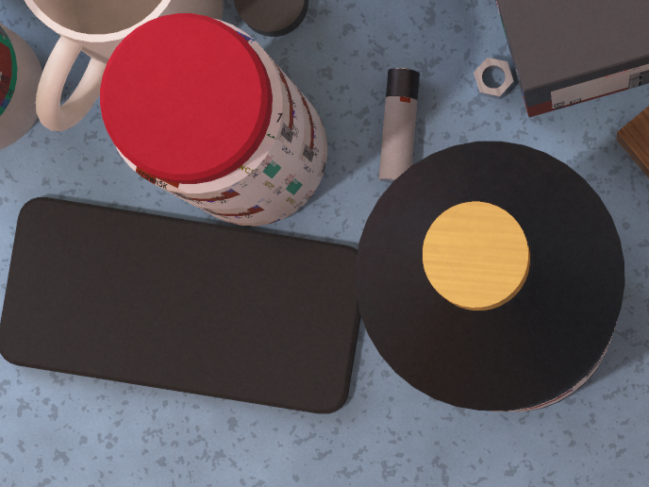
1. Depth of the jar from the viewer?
about 682 millimeters
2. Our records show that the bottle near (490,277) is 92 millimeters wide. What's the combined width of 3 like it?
276 millimeters
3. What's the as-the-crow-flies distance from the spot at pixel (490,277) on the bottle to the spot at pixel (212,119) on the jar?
about 226 millimeters
